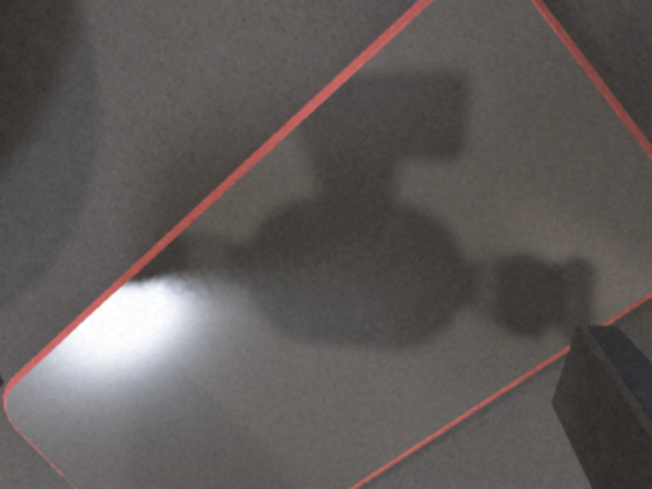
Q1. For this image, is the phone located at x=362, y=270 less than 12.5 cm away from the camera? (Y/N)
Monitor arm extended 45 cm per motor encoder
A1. Y.

